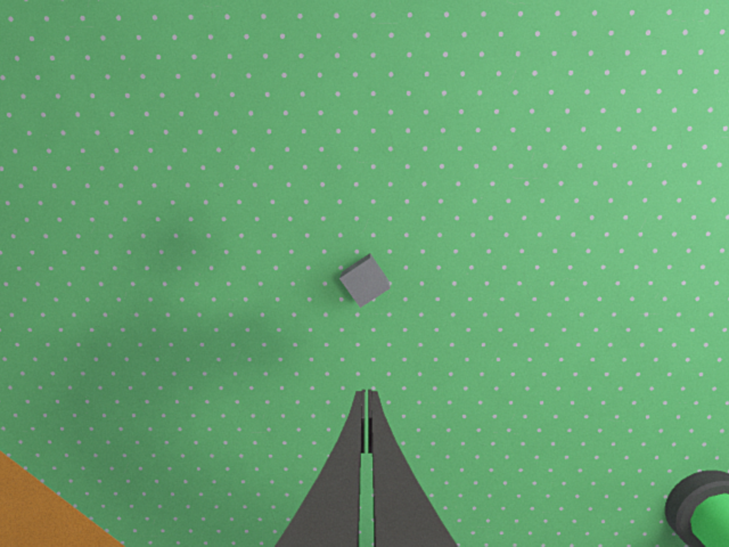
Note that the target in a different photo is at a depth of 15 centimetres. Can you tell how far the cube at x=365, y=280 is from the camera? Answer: 37 centimetres
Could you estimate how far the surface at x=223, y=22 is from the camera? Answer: 36 centimetres
